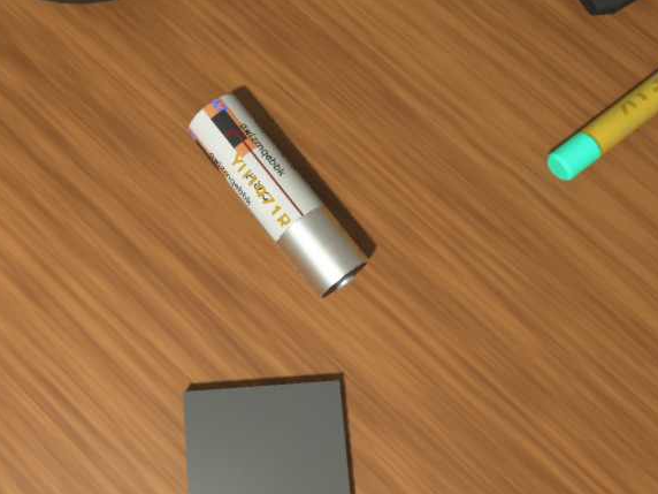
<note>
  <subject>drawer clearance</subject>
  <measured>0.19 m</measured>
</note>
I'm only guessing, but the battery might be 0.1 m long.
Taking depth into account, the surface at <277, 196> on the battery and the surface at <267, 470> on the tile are 0.08 m apart.
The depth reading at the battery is 0.22 m.
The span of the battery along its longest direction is 0.07 m.
